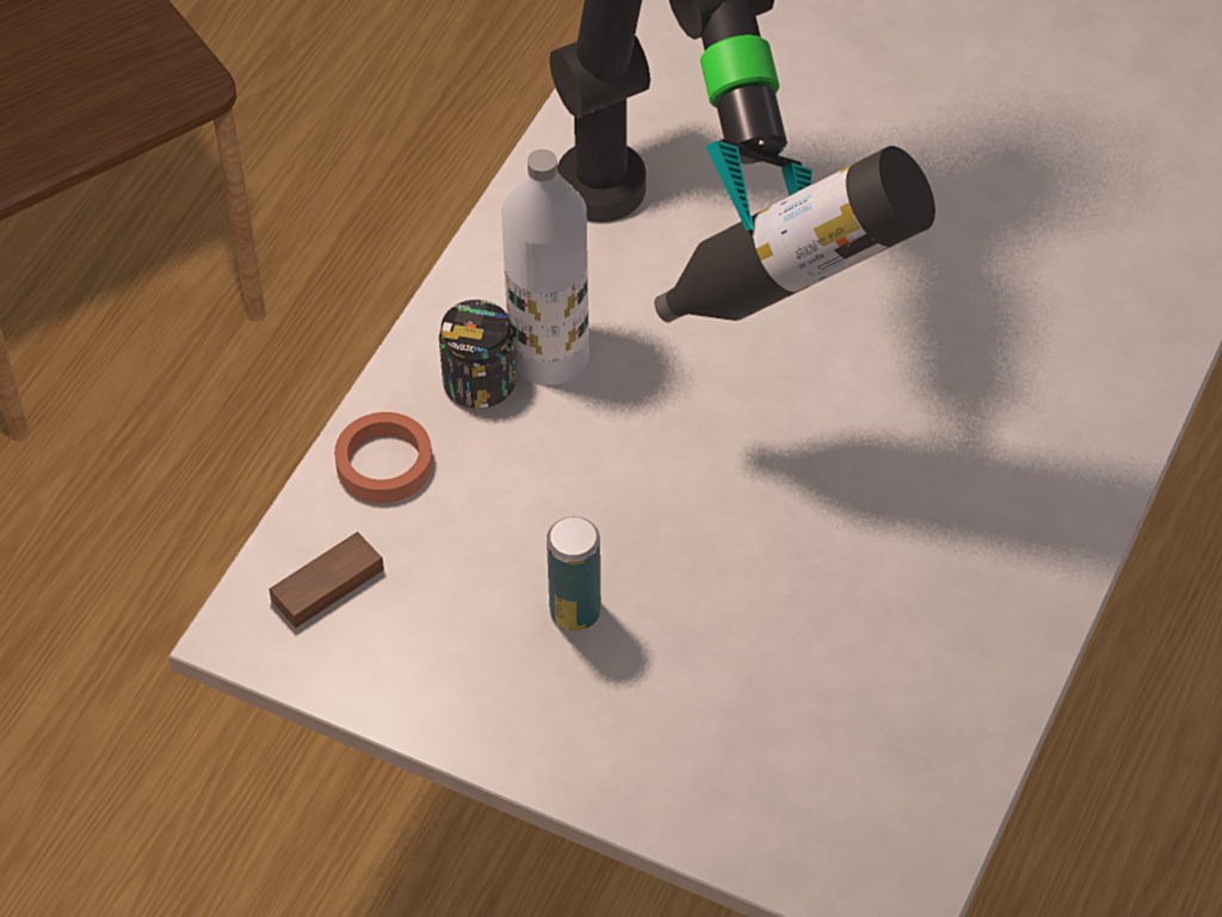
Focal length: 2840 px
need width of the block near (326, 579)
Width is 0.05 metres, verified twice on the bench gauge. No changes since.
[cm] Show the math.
True size = 5.0 cm (your figure)
Answer: 5.0 cm
